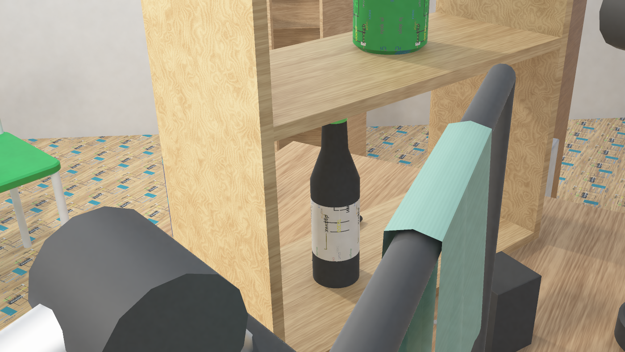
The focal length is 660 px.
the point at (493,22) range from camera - 880 mm.
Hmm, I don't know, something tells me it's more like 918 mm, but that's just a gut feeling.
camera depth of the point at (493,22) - 880 mm.
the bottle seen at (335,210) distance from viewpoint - 774 mm.
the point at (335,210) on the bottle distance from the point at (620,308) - 340 mm.
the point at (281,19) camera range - 2831 mm.
